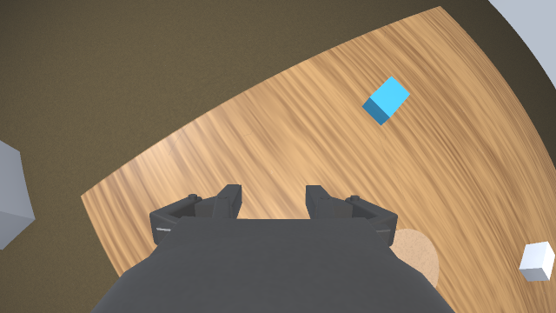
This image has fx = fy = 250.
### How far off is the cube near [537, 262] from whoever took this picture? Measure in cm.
20.7 cm.

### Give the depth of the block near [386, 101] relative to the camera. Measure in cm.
25.6 cm.

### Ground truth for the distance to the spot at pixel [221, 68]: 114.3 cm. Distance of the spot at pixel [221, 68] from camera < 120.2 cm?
Yes.

